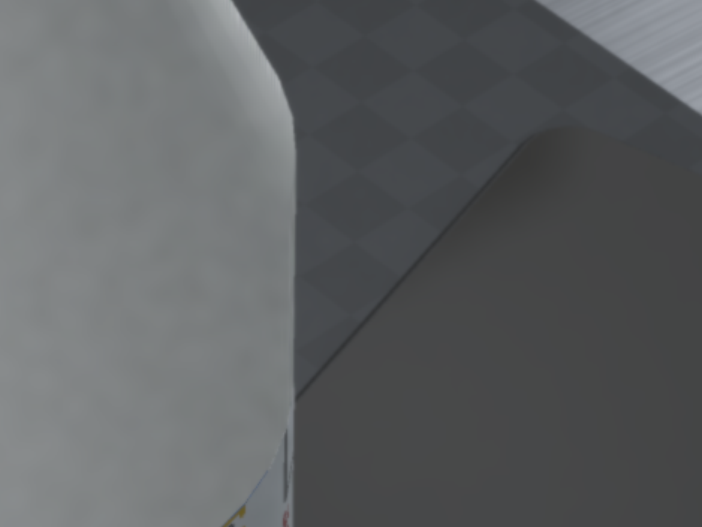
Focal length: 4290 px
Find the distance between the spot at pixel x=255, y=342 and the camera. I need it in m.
0.469 m
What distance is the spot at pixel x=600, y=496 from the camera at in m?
0.68 m
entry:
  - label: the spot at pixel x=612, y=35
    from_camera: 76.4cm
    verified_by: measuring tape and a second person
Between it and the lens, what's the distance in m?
0.764 m
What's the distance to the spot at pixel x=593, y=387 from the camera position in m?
0.688 m
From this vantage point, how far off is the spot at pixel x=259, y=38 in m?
0.761 m
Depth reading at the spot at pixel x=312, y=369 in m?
0.701 m
